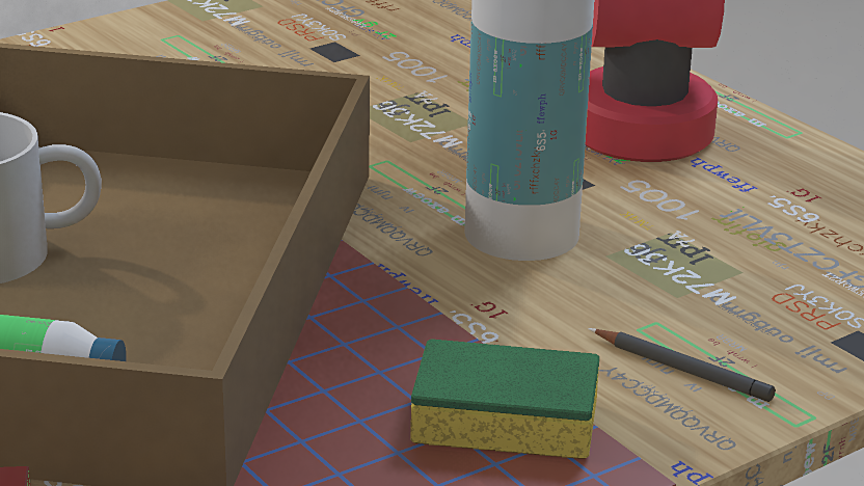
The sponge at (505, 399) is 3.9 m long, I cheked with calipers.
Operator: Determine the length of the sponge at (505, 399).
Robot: That 3.9 m doesn't fit this picture. I'd estimate 3.9 inches.
